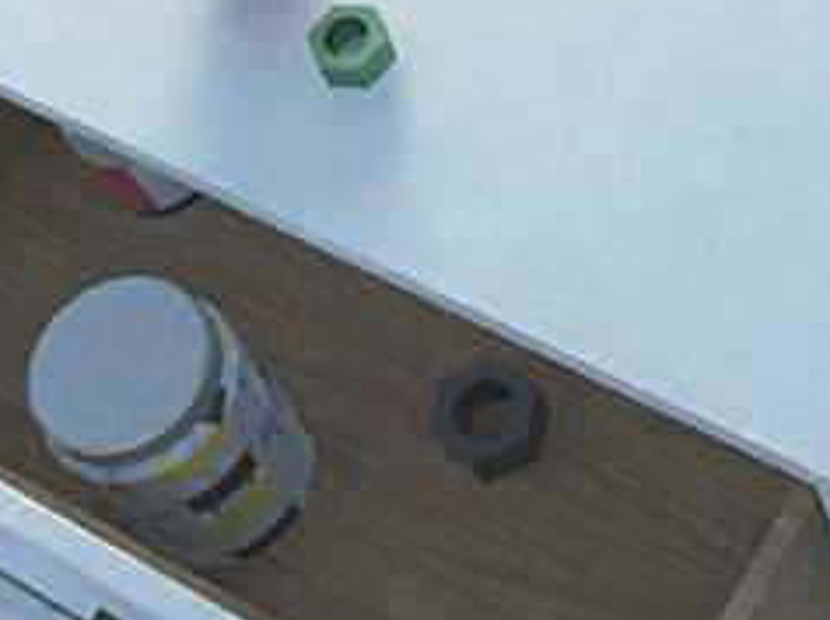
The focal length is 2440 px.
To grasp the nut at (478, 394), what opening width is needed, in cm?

4.3 centimetres

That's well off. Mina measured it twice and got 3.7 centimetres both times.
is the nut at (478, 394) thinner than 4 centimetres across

Yes

